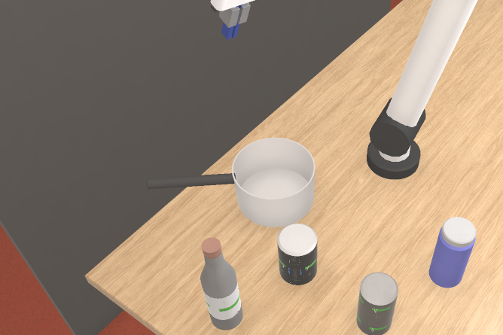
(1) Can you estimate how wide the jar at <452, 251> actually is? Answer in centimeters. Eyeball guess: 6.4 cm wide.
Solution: 6.1
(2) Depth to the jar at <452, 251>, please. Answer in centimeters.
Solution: 110.6
